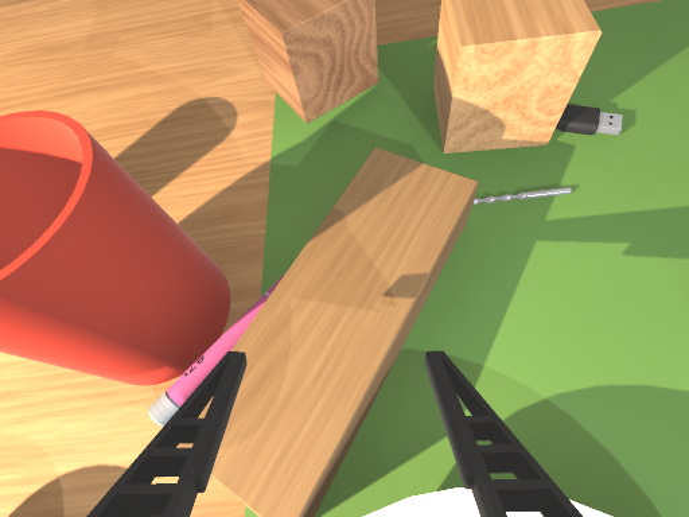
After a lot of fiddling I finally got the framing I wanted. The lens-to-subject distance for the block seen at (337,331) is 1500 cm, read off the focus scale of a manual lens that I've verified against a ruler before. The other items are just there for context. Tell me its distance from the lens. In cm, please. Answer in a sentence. It looks closer to 13.7 cm, so I'd double-check that 1500 cm.
